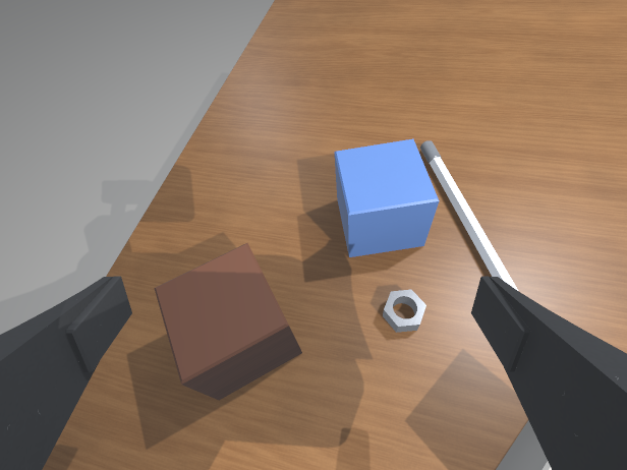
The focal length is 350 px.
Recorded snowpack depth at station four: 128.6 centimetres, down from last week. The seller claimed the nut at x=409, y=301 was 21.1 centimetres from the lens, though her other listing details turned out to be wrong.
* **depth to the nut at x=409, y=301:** 15.6 centimetres
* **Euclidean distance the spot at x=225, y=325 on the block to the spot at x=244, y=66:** 23.2 centimetres
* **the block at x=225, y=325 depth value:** 12.2 centimetres
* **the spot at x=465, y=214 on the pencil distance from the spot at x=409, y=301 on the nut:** 5.6 centimetres
